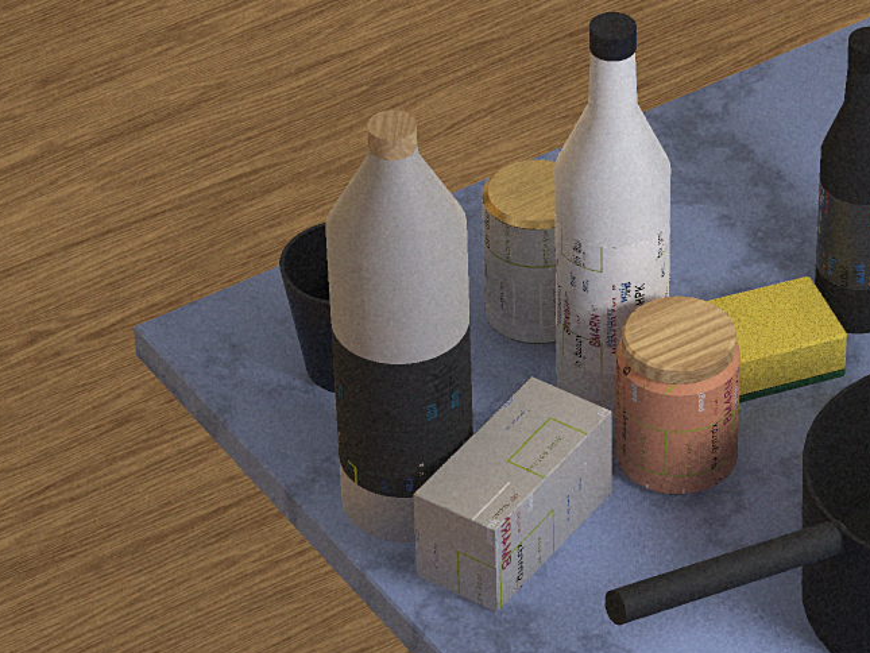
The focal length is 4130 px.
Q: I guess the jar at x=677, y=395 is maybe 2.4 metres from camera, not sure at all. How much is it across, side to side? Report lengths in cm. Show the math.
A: Distance from the camera ≈ 270.2 cm
Endpoints: (617, 395), (738, 395)
Size in pixels = 738 - 617 = 121 px
Physical size = distance from the camera · size in pixels / focal length = 270.2 · 121 / 4130 = 7.9 cm
